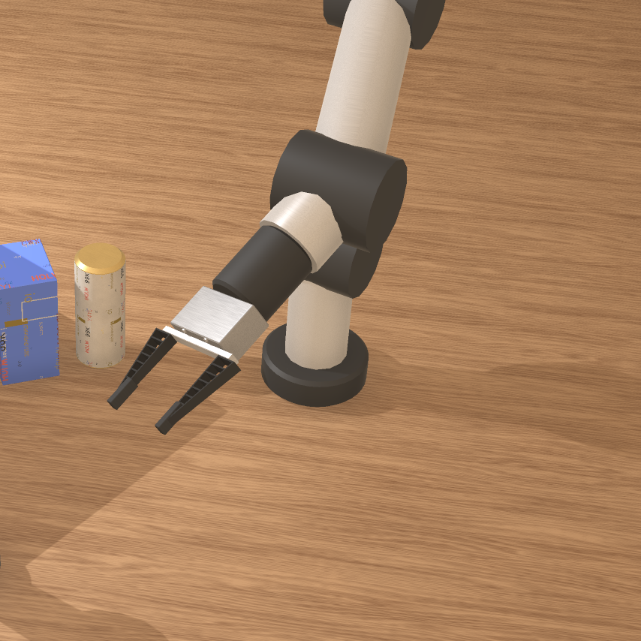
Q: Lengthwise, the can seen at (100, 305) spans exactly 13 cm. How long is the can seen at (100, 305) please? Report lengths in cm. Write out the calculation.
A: Real size = 13.0 cm (as stated)
So the length is 13.0 cm.
